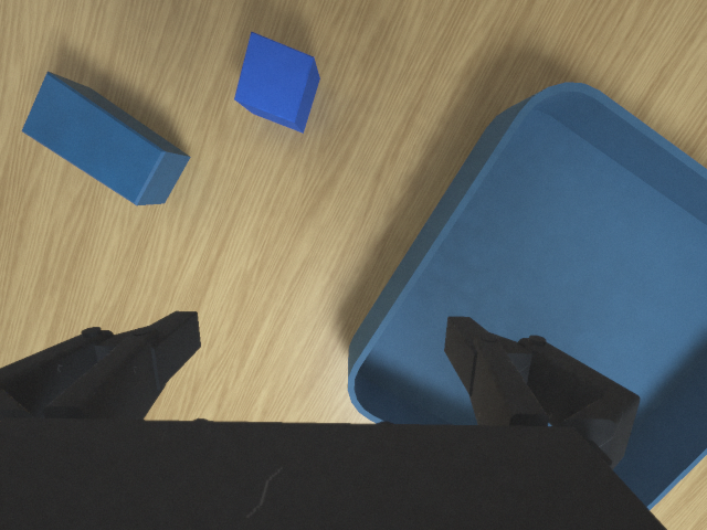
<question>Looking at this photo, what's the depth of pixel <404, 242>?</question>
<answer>25.9 centimetres.</answer>
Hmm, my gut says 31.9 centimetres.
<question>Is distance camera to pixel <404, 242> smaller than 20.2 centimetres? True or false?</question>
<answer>False.</answer>
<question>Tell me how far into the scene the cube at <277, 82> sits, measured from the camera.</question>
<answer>19.4 centimetres.</answer>
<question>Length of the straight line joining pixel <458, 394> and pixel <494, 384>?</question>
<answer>24.4 centimetres.</answer>
